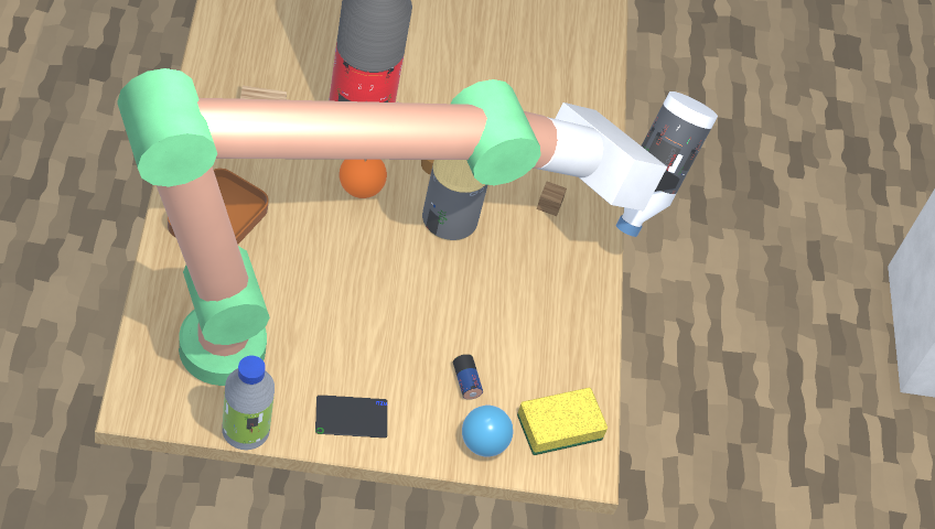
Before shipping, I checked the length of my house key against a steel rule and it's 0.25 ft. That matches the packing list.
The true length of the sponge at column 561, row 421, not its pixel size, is 0.3 ft.
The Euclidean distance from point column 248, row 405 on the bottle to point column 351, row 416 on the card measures 0.5 ft.
